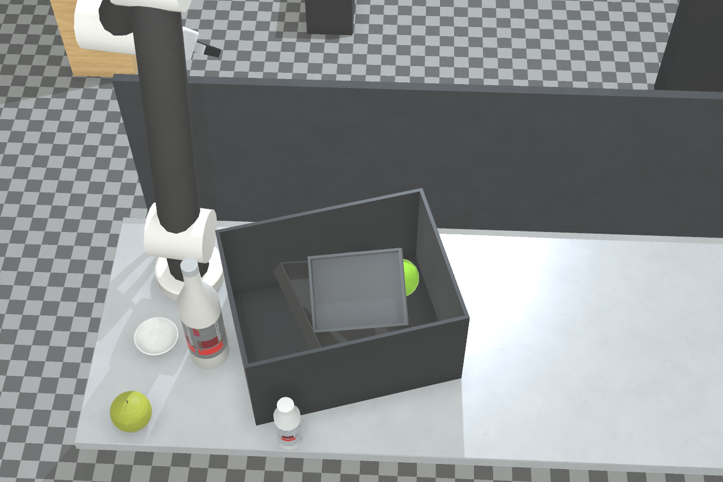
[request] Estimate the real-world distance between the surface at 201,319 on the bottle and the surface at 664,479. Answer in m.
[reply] 1.38 meters
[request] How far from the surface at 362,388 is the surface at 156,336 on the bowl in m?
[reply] 0.43 meters
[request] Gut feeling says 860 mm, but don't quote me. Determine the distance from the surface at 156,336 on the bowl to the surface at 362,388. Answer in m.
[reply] 0.43 meters
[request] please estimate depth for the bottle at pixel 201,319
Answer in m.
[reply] 1.96 meters
